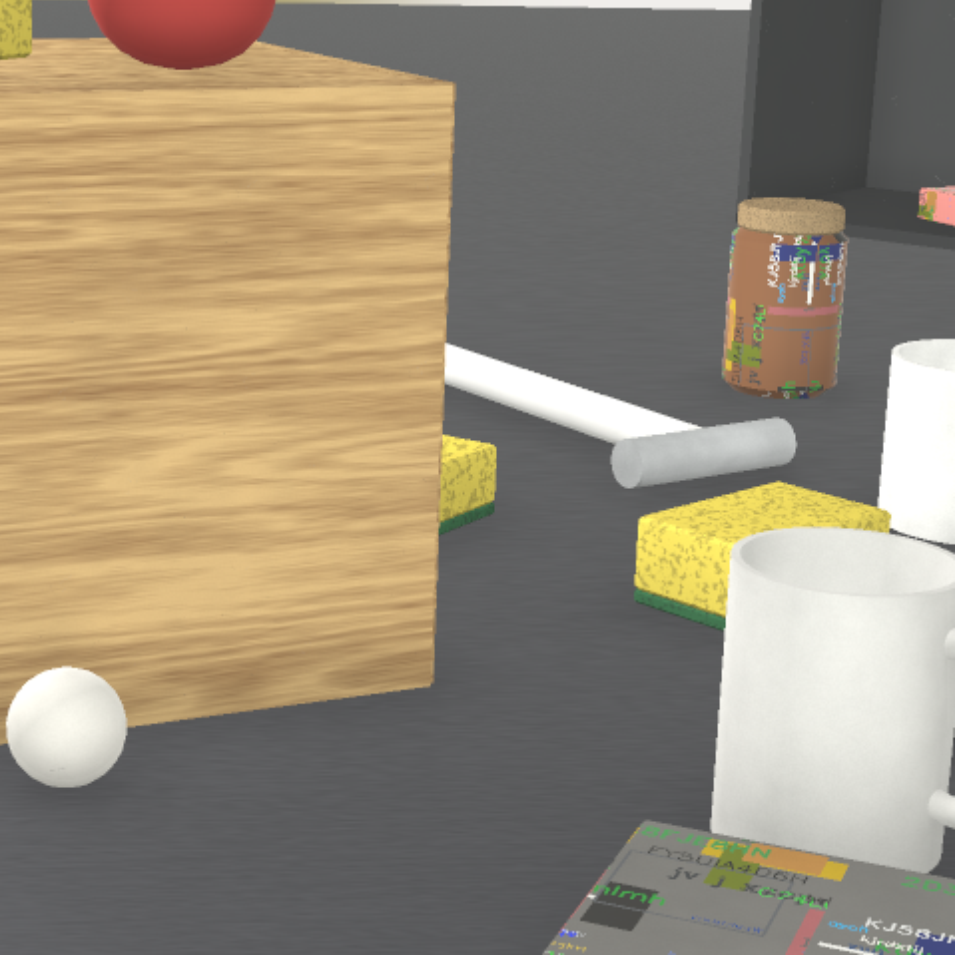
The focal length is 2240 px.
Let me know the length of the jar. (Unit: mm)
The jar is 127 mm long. 127 mm
